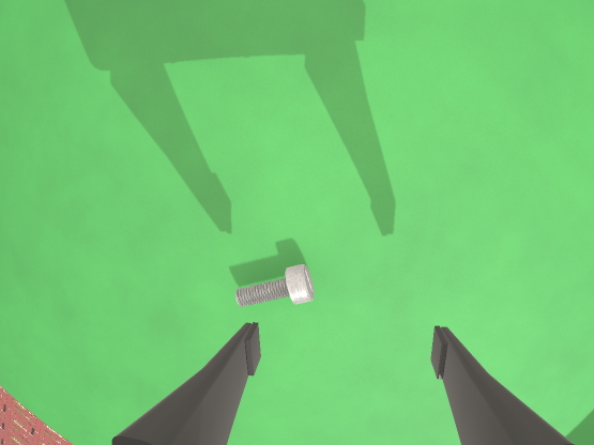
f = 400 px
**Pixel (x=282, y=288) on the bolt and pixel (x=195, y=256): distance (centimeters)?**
My estimate is 5.2cm.

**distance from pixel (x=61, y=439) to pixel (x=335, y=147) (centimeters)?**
I'd say 221.3cm.

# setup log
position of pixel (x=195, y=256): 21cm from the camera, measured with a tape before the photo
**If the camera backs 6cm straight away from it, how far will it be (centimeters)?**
That would be 27cm.

